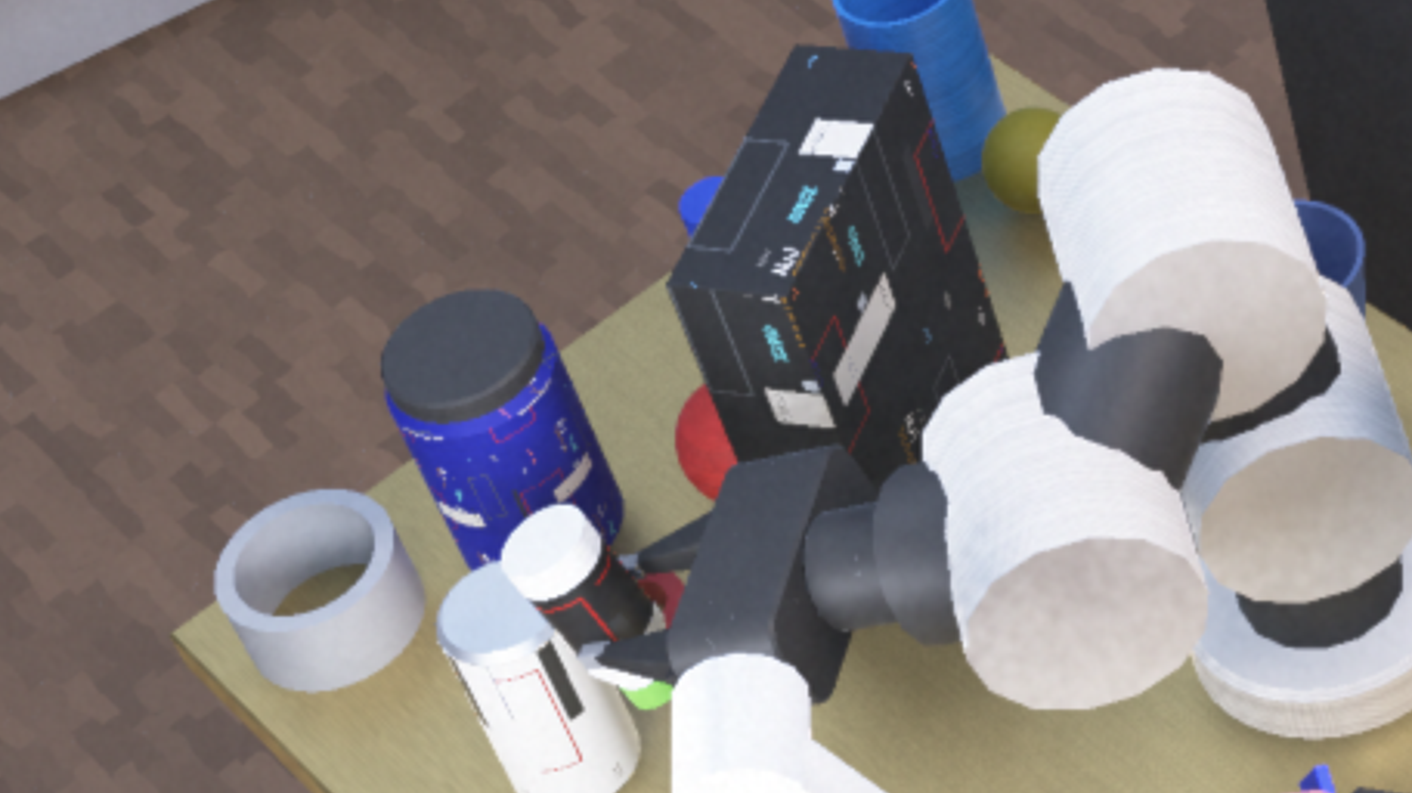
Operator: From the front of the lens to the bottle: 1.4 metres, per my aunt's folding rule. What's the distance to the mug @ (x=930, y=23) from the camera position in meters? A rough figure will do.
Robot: About 1.7 metres
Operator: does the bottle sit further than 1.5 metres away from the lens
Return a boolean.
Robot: False
